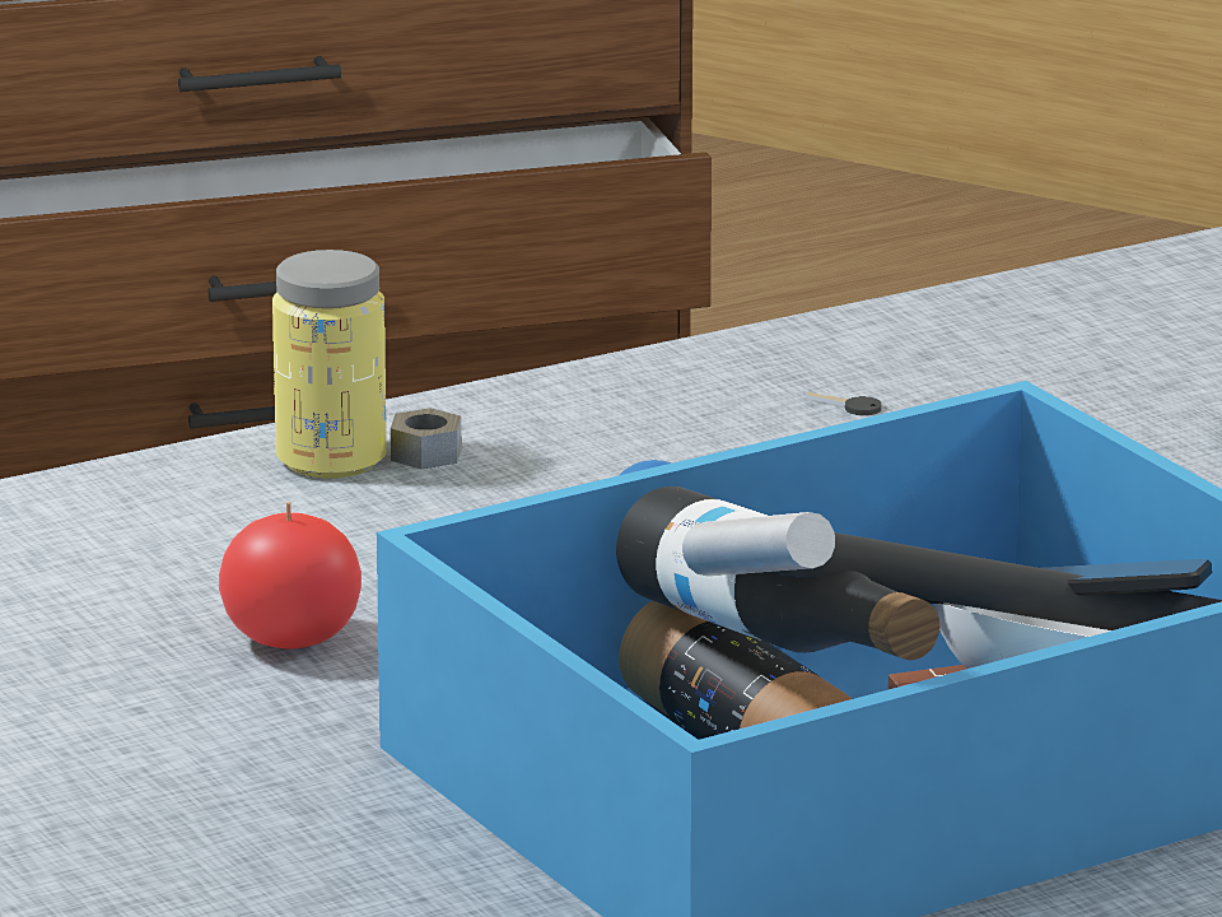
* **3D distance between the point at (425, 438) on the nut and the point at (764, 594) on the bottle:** 1.6 ft
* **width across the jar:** 0.2 ft
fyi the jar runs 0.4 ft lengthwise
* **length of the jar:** 0.4 ft
